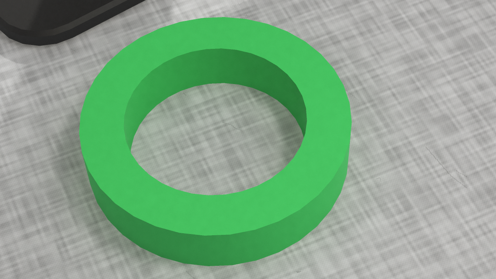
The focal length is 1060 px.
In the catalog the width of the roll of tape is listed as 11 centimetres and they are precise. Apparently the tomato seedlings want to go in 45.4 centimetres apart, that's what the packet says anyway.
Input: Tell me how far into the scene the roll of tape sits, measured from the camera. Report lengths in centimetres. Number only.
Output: 40.8
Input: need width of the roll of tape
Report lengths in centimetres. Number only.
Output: 11
